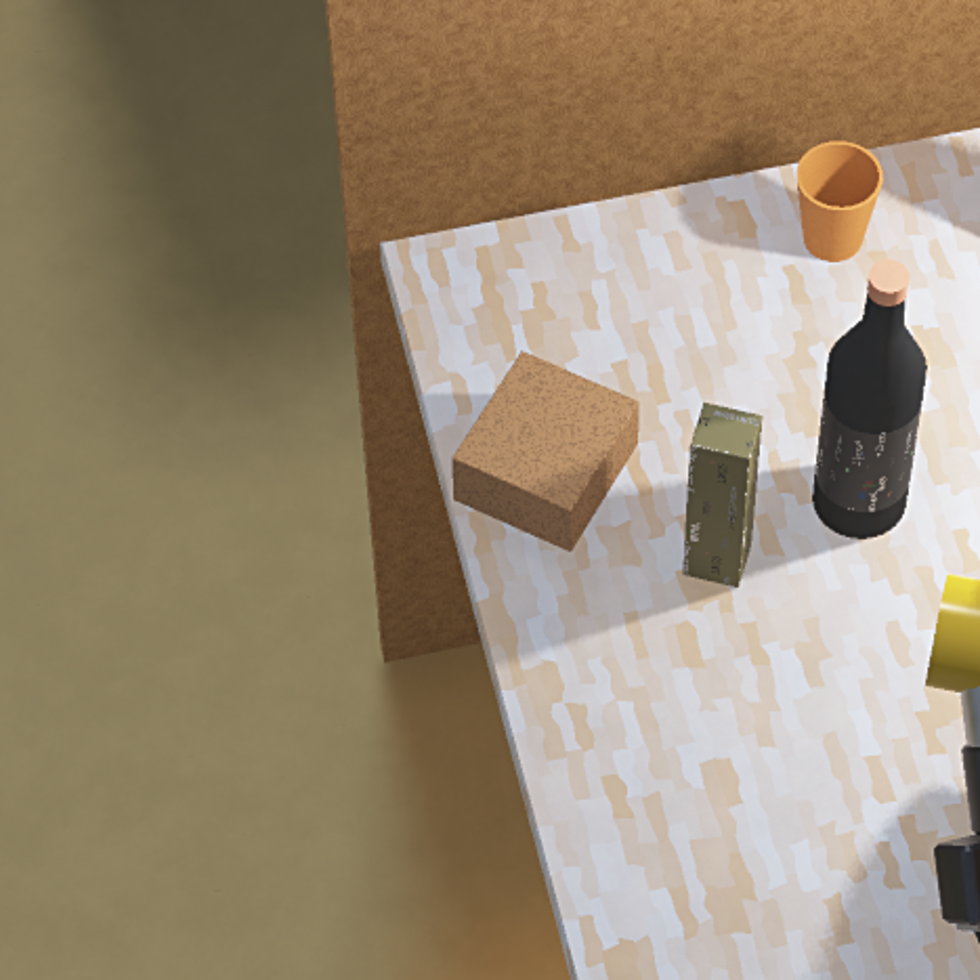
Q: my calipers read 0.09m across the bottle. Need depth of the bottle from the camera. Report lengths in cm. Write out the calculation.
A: True size ≈ 9.0 cm (from the question)
Opposite edges: (825, 393), (919, 405)
Size in pixels = √((919 − 825)² + (405 − 393)²) = 95 px
Focal length ≈ 3560 px
Distance = focal length × true size ÷ size in pixels = 3560 × 9.0 ÷ 95 = 337.3 cm
